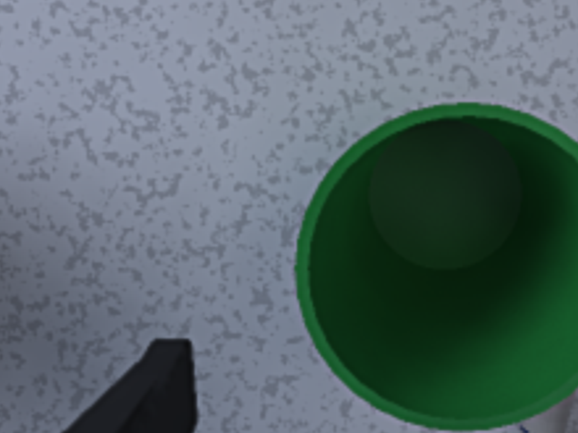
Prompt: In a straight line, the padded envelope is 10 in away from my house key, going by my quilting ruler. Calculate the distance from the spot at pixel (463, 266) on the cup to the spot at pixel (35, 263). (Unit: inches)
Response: 5.4

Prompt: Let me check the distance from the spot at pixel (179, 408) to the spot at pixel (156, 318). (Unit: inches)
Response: 7.2

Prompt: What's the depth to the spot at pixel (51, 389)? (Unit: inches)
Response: 13.4

